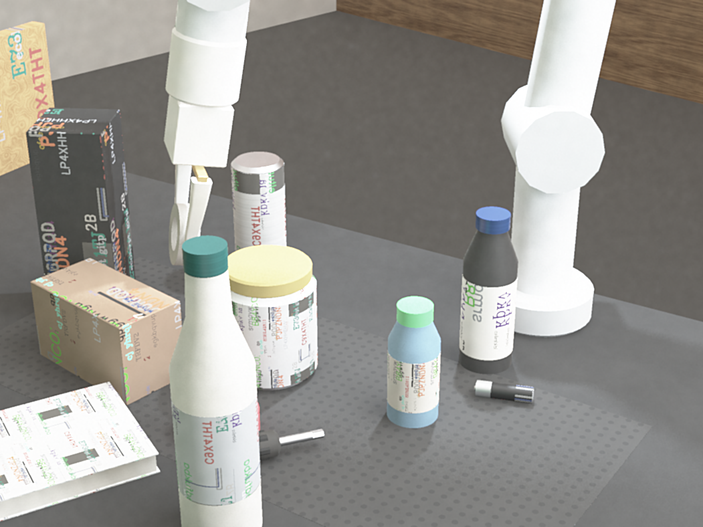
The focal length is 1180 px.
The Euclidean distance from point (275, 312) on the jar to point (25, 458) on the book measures 23.6 centimetres.
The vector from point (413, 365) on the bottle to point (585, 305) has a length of 24.5 centimetres.
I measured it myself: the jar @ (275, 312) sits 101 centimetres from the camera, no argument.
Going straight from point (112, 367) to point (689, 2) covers 326.5 centimetres.
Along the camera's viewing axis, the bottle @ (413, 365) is 96.9 centimetres out.
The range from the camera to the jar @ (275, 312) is 101 centimetres.
